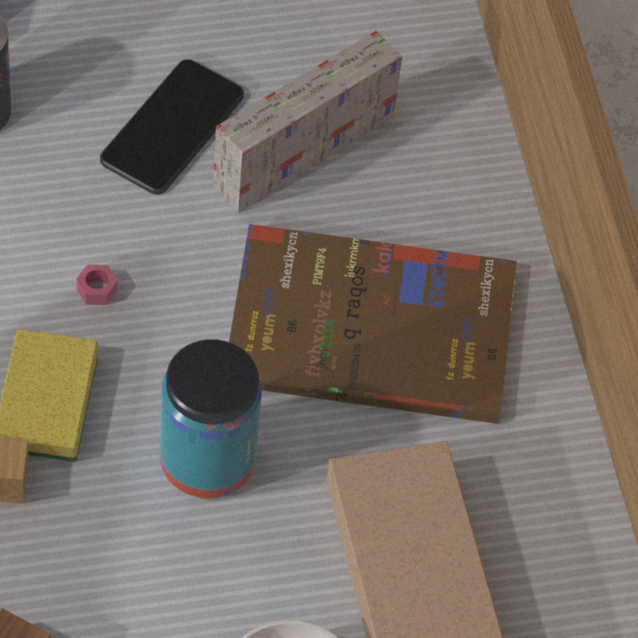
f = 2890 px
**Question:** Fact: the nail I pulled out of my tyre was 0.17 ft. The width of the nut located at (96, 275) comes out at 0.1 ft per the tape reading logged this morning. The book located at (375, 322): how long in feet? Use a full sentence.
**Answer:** The span of the book located at (375, 322) along its longest direction is 0.7 ft.

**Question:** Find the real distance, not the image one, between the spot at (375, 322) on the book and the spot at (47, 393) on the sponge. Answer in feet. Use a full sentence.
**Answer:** A straight line from the spot at (375, 322) on the book to the spot at (47, 393) on the sponge would be 0.8 ft long.

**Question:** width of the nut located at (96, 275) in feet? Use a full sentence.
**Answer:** The width across the nut located at (96, 275) works out to 0.1 ft.

